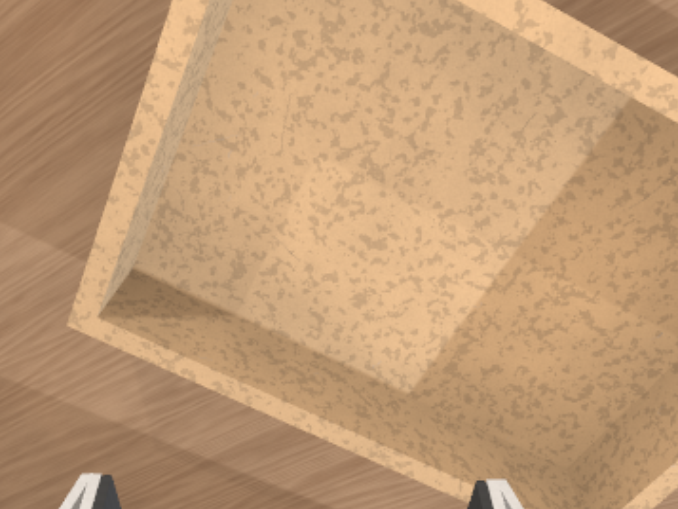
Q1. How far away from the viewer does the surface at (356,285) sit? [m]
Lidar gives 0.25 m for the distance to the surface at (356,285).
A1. 0.25

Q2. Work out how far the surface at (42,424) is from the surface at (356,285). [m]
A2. 0.172

